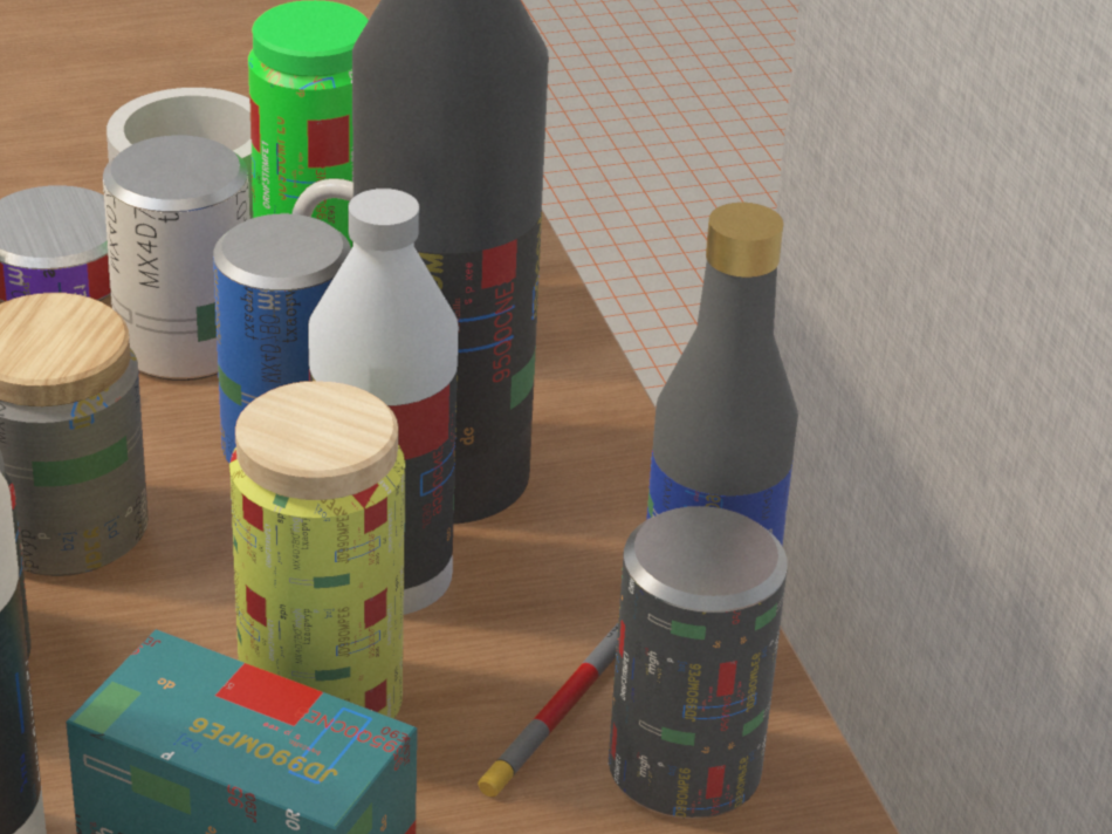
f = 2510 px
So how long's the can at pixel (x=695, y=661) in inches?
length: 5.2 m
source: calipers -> That 5.2 m doesn't fit this picture. I'd estimate 5.2 inches.
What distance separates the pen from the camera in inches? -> 43.2 inches from the camera.
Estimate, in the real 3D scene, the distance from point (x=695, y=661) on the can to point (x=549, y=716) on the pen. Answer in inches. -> It comes to 4.4 inches.
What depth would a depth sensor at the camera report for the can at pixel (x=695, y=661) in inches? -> 39.5 inches, roughly.
